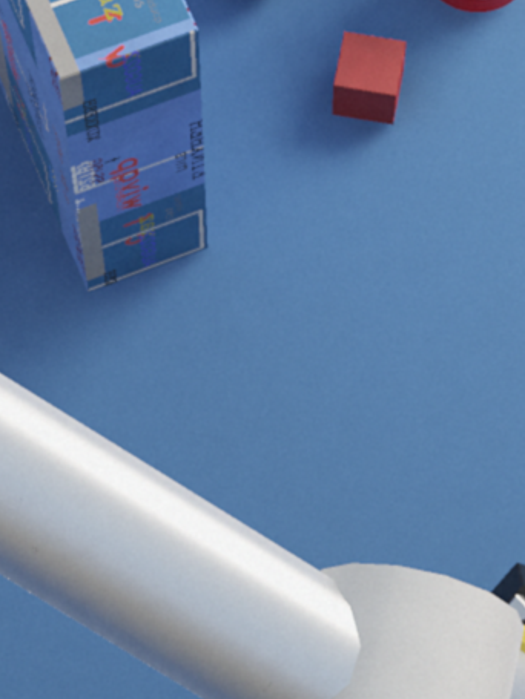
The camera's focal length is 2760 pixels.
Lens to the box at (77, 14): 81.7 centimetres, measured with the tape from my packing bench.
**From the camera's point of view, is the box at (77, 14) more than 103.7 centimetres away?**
no

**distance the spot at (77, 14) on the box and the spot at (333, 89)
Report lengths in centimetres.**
16.3 centimetres

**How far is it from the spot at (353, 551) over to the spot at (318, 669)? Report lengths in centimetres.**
33.1 centimetres

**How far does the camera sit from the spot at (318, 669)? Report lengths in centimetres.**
58.2 centimetres

